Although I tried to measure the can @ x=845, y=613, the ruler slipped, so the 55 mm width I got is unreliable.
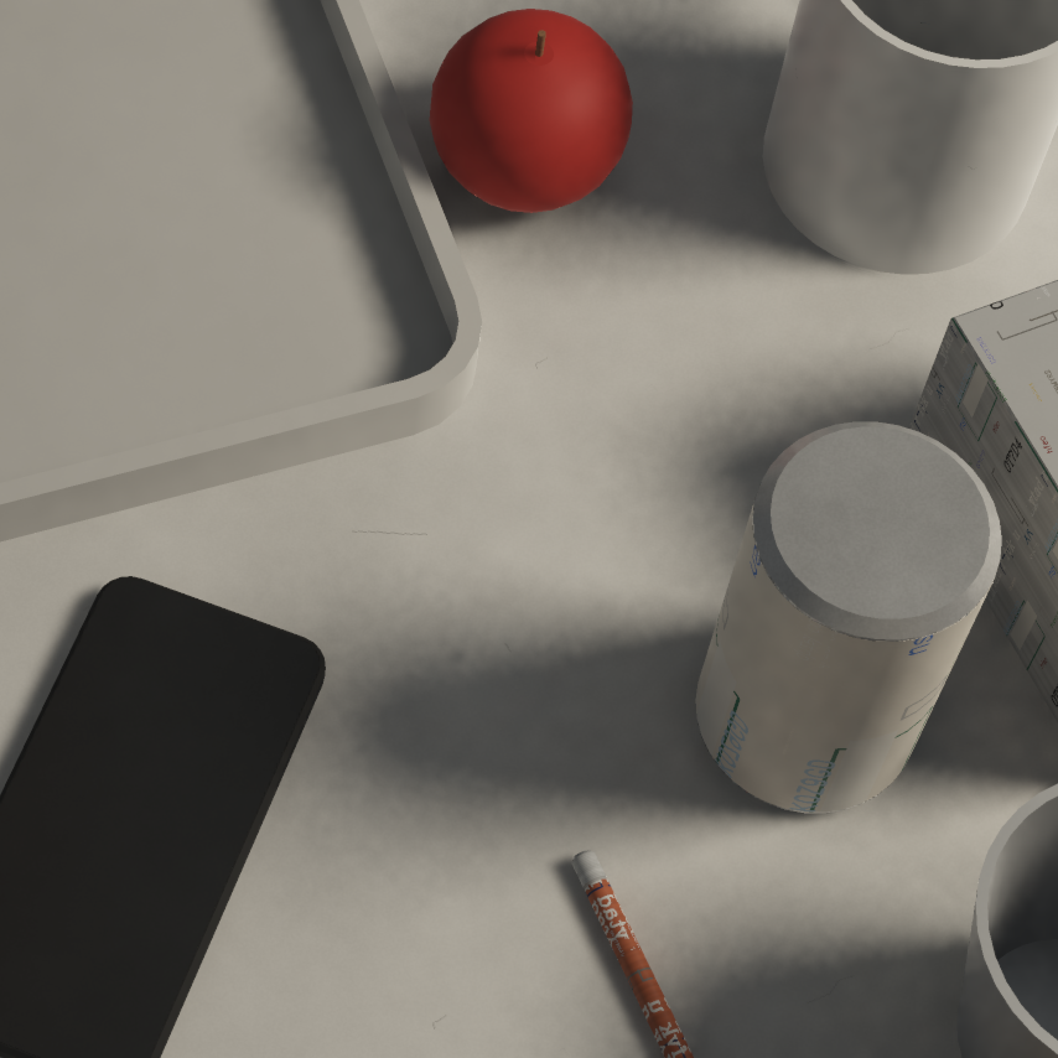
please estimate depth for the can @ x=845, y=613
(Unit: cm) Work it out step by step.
Actual size ≈ 6.4 cm
Opposite edges: (730, 580), (957, 655)
Apparent size = √((957 − 730)² + (655 − 580)²) = 239 px
Focal length ≈ 3020 px
Distance from the camera = focal length × actual size / apparent size = 3020 × 6.4 / 239 = 80.9 cm
